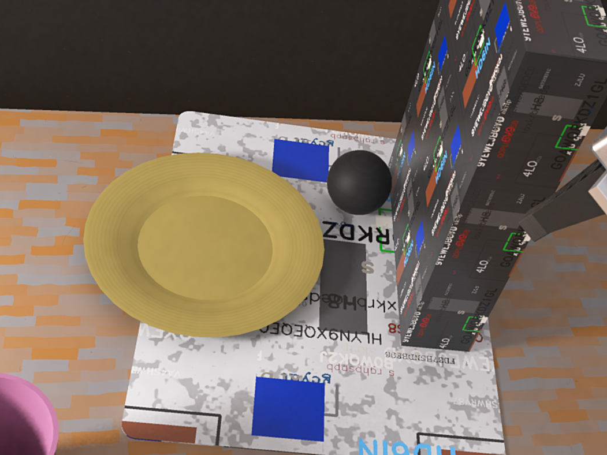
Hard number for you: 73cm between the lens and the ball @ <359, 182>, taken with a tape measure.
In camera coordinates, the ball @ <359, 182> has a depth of 73cm.
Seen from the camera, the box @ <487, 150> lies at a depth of 52.3cm.
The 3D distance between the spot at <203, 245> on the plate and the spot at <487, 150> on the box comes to 28.3cm.
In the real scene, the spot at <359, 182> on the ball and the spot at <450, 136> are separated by 13.9cm, point to point.
